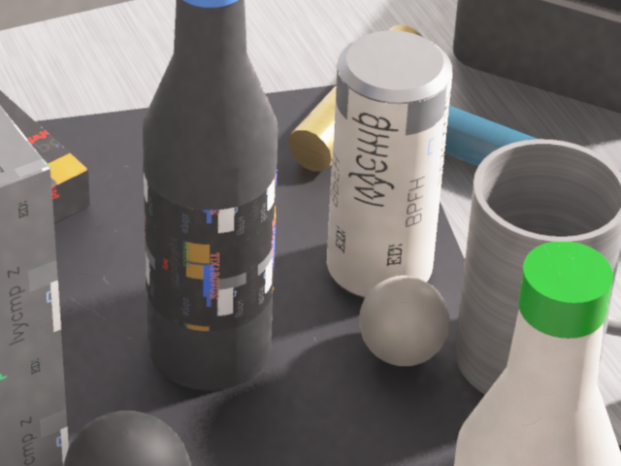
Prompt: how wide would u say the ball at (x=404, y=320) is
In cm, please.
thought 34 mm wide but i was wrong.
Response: 4.2 centimeters

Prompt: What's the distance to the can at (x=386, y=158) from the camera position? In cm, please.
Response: 92.1 centimeters

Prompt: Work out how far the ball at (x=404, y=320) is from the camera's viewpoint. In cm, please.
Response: 92.3 centimeters

